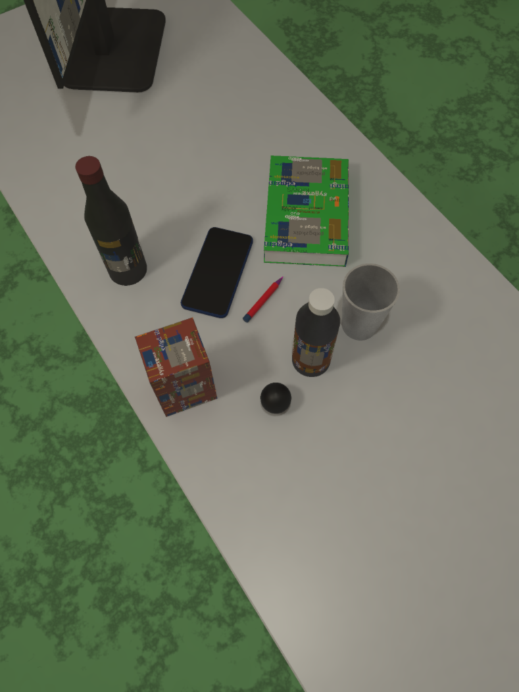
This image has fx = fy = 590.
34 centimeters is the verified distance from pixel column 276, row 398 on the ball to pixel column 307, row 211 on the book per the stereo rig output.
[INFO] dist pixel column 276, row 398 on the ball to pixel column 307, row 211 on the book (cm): 34
